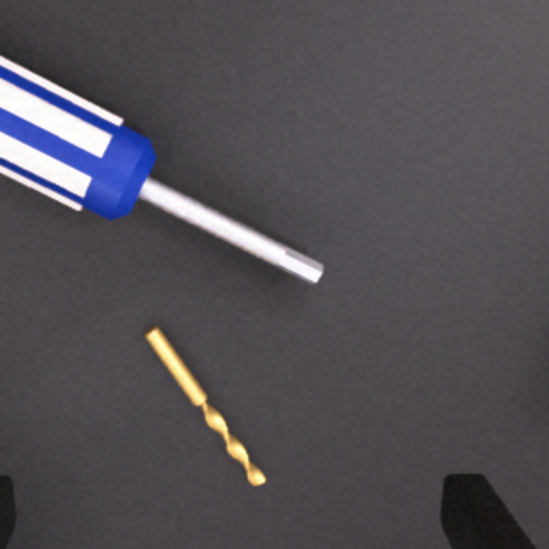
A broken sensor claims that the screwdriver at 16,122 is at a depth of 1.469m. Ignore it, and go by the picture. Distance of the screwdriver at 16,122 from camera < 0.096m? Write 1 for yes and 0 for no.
0
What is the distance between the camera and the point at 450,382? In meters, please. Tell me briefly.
Estimated at 0.188m.
